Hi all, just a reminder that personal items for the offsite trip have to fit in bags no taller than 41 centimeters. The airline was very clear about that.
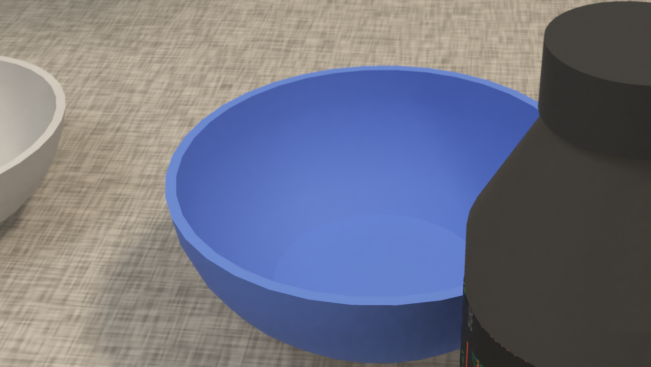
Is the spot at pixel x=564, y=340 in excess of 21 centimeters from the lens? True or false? false
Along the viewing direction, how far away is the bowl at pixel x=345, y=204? The range from the camera to the bowl at pixel x=345, y=204 is 33 centimeters.
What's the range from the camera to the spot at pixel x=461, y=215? The spot at pixel x=461, y=215 has a depth from the camera of 33 centimeters.
